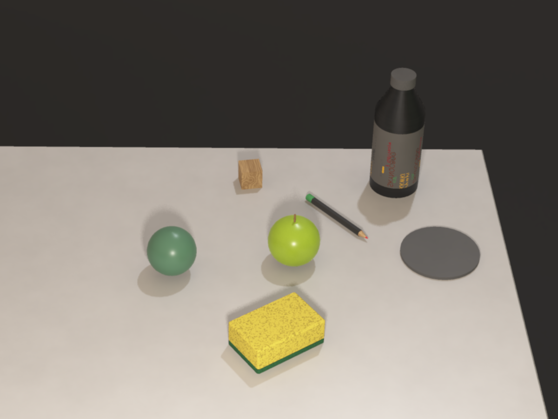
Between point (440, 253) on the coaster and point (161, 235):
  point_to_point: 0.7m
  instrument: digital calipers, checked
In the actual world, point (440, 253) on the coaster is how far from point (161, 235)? The stated value is 0.7m.
